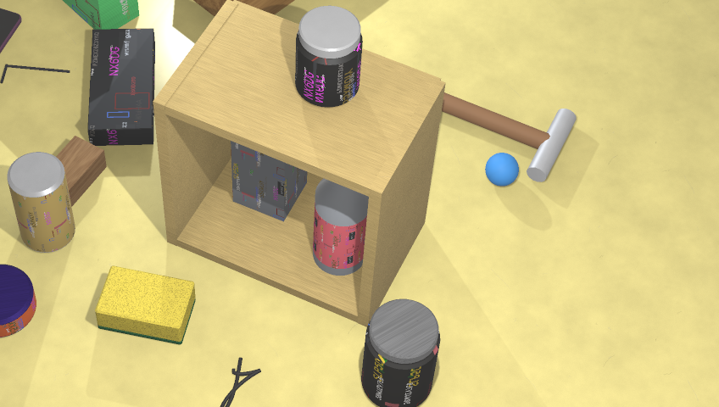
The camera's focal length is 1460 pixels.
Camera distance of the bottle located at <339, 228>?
about 168 centimeters
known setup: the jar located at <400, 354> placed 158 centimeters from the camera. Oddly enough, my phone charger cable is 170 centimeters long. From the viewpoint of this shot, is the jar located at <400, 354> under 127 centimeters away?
no
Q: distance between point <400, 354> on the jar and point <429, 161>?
about 25 centimeters
